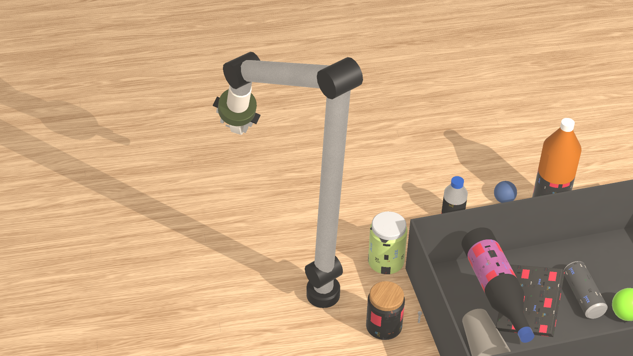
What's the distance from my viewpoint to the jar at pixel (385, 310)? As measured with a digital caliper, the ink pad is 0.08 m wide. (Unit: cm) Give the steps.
Real span: about 7.8 cm
Edge pixels: (367, 309), (403, 311)
Apparent span = sqrt((403 - 367)^2 + (311 - 309)^2) = 36 px
Focal length: about 1130 px
Depth = focal length * real span / apparent span = 1130 * 7.8 / 36 = 244.8 cm
